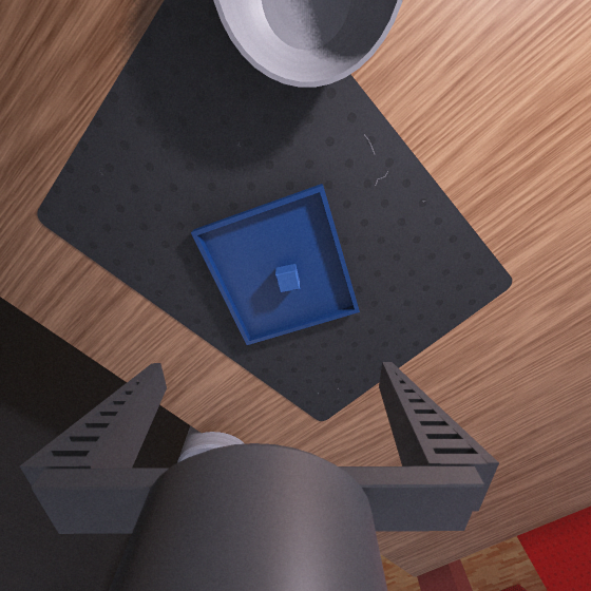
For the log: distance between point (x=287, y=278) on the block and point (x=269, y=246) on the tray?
34 millimetres
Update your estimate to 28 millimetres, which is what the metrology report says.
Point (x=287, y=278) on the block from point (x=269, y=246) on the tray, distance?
28 millimetres
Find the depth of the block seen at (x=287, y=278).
233 millimetres
